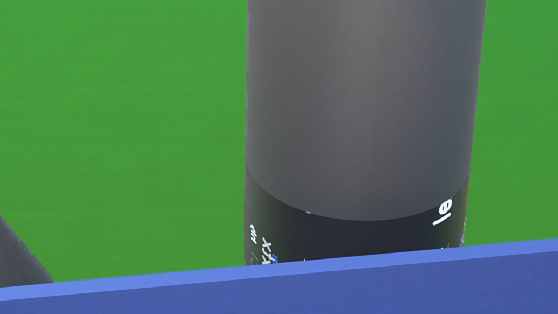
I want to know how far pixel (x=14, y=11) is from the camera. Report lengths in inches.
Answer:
68.8 inches.
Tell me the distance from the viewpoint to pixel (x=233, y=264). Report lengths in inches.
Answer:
76.2 inches.
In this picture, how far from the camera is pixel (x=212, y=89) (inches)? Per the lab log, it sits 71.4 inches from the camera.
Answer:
71.4 inches.
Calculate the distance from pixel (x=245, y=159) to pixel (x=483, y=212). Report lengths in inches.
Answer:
50.7 inches.
